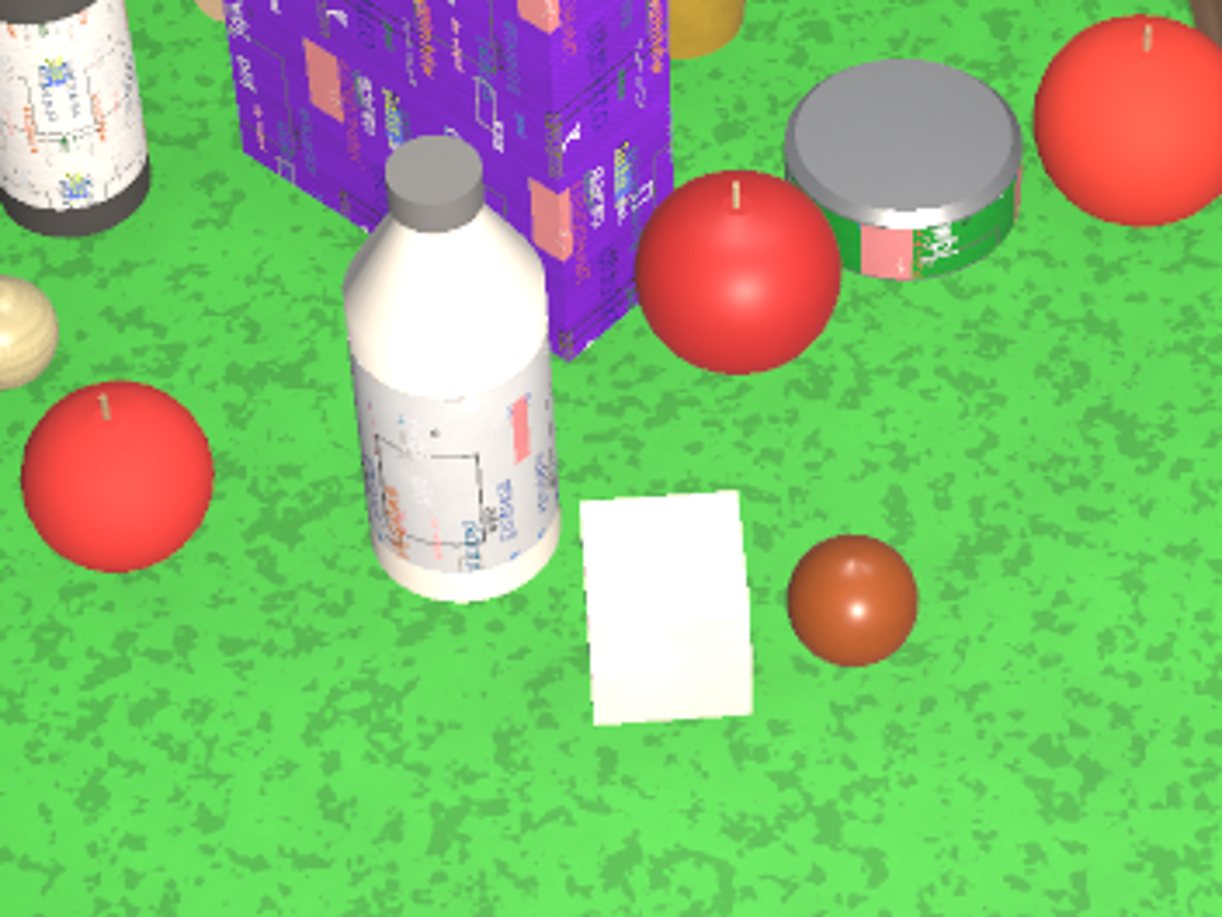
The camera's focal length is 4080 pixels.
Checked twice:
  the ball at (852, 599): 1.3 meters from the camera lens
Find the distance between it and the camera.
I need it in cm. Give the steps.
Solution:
Depth = 130.0 cm (from the question)
Answer: 130.0 cm
